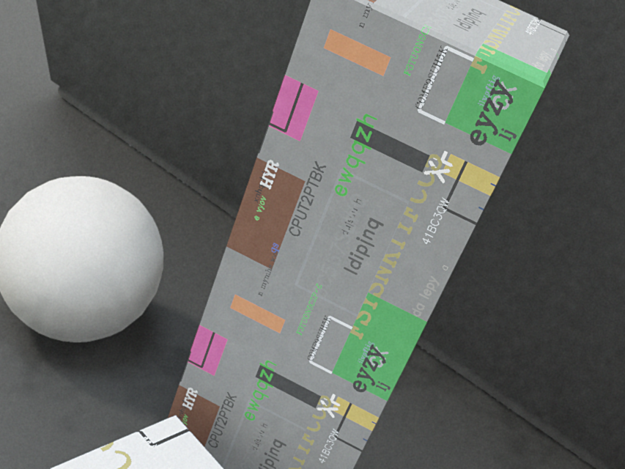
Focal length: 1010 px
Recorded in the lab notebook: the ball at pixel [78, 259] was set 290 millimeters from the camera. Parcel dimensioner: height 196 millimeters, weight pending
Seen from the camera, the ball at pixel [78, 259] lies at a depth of 290 millimeters.
